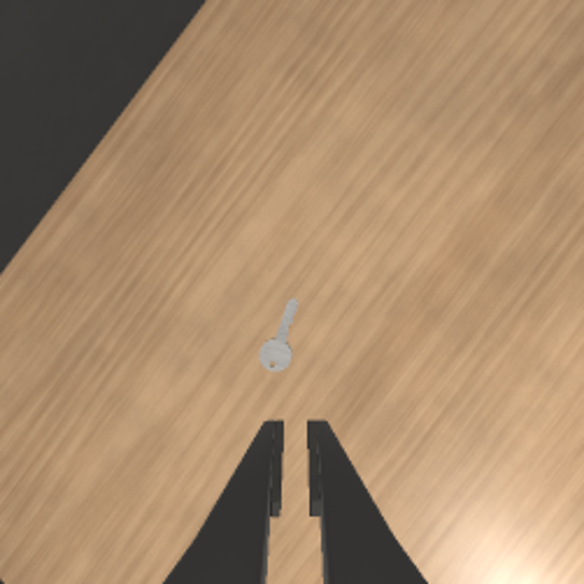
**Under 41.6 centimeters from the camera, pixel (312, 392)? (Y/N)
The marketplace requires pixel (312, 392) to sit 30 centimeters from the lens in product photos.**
Y

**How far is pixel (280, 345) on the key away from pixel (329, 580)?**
22.3 centimeters

